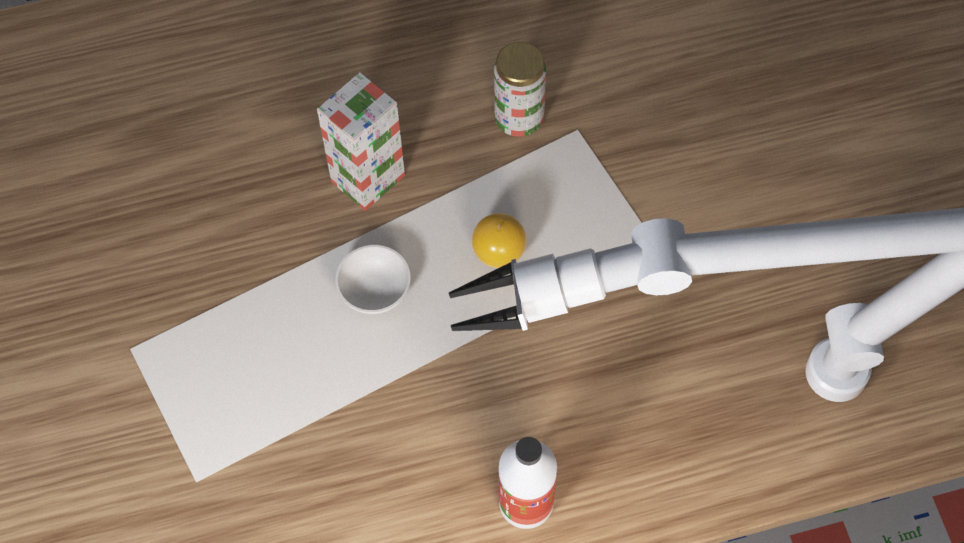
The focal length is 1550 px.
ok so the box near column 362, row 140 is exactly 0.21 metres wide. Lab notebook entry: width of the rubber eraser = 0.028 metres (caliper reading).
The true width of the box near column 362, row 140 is 0.21 metres.
